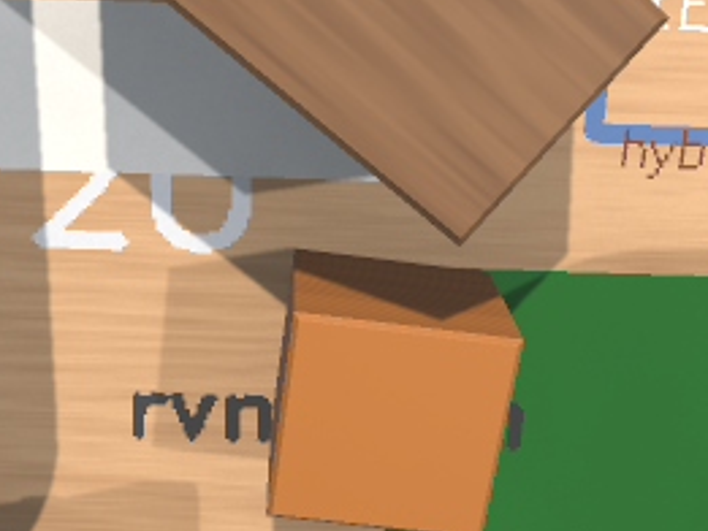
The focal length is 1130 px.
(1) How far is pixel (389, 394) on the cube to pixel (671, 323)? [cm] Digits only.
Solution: 5.3
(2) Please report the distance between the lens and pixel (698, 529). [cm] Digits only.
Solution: 18.2
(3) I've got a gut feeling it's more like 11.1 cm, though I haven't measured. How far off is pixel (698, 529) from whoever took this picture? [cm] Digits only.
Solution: 18.2
